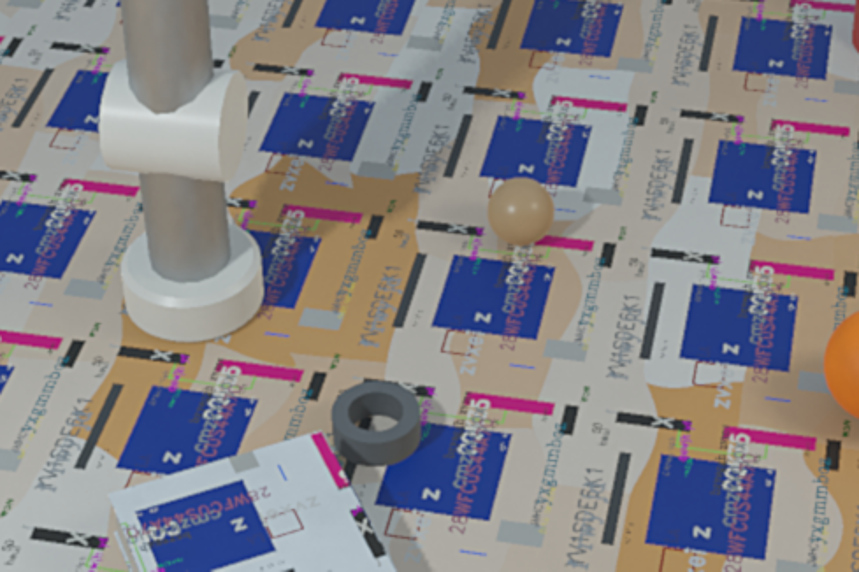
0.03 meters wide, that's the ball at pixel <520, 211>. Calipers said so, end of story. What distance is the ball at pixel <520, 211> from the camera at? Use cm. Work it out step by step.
Physical size: about 3.0 cm (your figure)
Edge pixels: (487, 211), (554, 211)
Apparent size = 554 - 487 = 67 px
Focal length: about 2250 px
Distance from the camera = focal length * physical size / apparent size = 2250 * 3.0 / 67 = 100.7 cm
